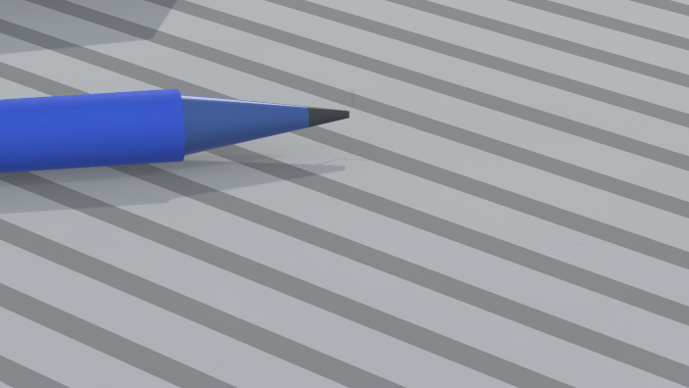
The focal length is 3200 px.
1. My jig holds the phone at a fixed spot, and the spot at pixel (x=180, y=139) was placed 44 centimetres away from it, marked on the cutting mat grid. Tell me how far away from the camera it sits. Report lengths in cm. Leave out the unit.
44
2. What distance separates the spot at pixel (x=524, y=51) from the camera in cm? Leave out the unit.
50
